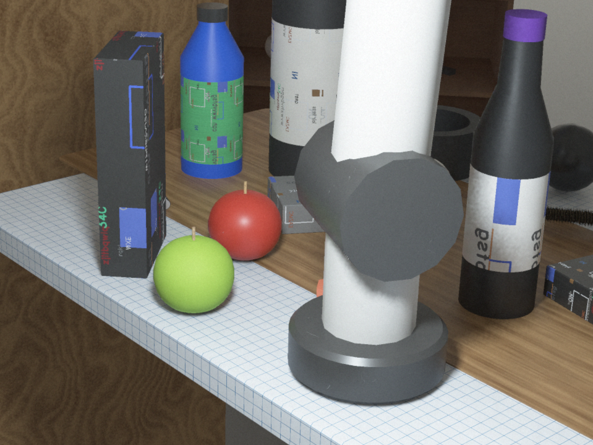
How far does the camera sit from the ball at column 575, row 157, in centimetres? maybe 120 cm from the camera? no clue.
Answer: Roughly 115.6 cm
